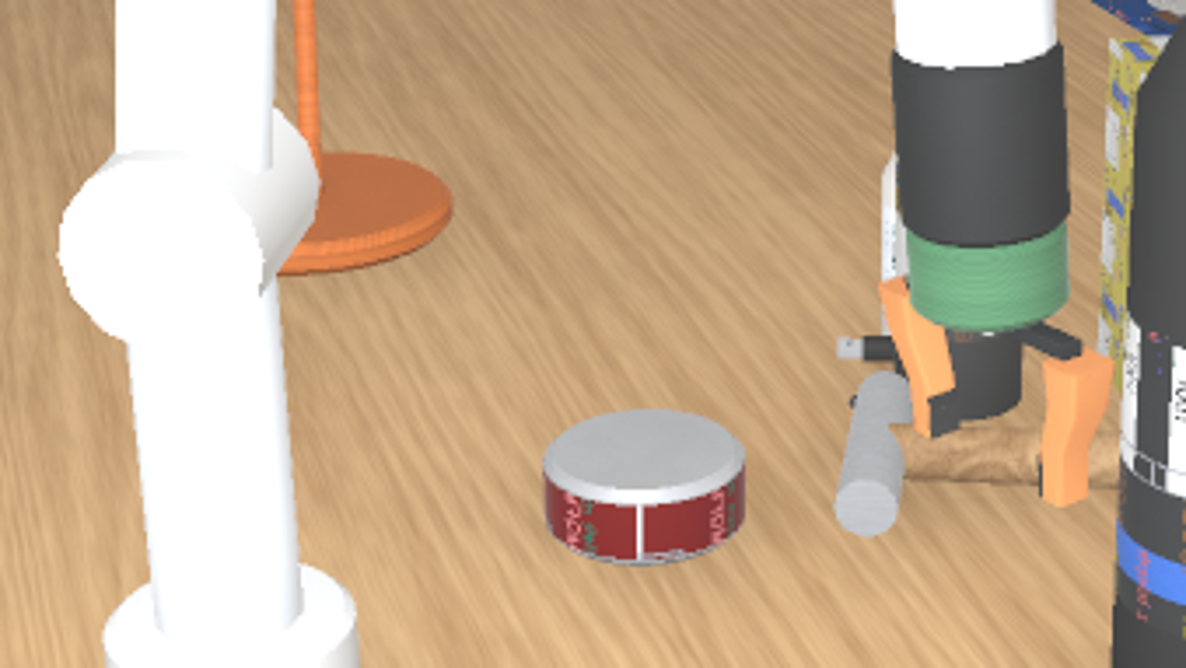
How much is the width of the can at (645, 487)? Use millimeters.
82
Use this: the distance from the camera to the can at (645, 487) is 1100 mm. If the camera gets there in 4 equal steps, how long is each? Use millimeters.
275
